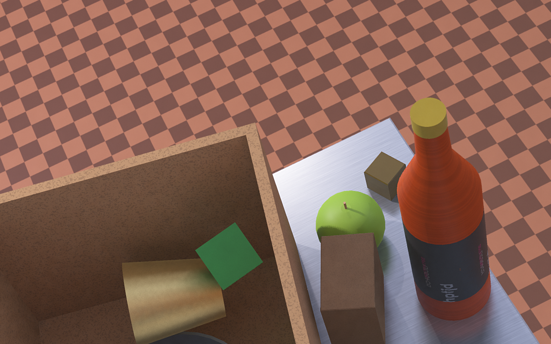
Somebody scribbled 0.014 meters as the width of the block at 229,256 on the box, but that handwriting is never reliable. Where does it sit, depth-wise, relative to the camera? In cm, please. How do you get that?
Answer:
Physical size ≈ 4.5 cm
Endpoints: (209, 270), (249, 242)
Size in pixels = sqrt((249 - 209)^2 + (270 - 242)^2) = 49 px
Focal length ≈ 1240 px
Depth = focal length * physical size / size in pixels = 1240 * 4.5 / 49 = 113.9 cm
